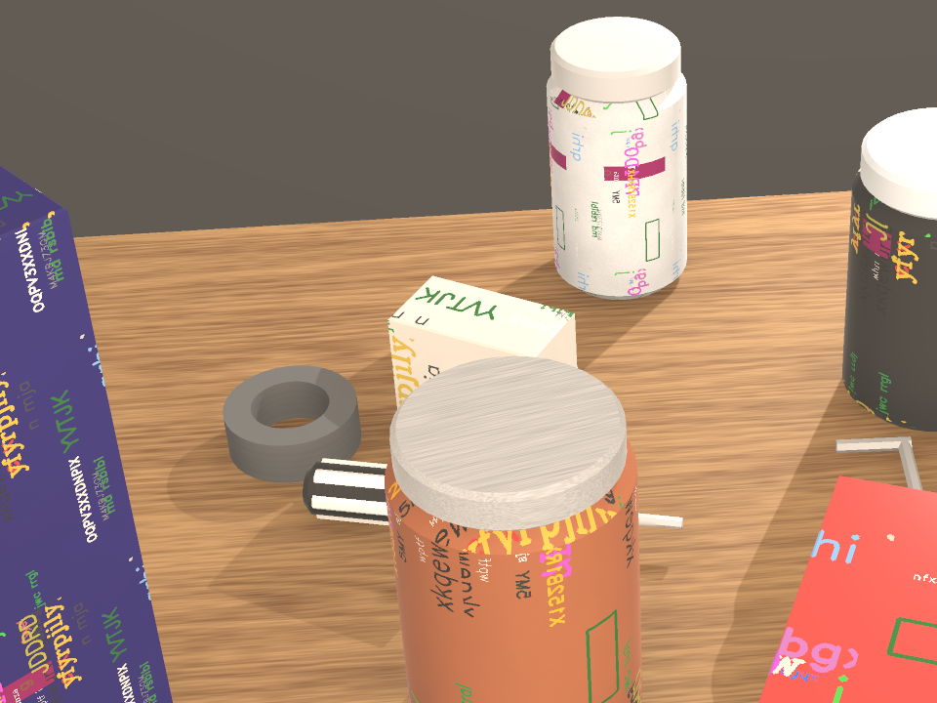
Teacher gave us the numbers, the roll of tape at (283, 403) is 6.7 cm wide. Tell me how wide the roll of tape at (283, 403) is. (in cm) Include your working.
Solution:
Physical span ≈ 6.7 cm (as stated)
There's nothing to calculate: the width is 6.7 cm.
